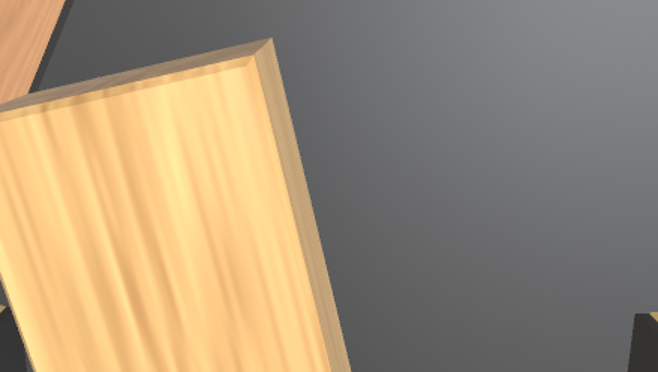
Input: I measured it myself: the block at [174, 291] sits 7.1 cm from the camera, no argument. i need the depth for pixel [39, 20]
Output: The depth is 64.3 cm.
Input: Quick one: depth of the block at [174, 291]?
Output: 7.1 cm from the camera.
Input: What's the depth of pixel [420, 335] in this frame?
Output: 9.4 cm.
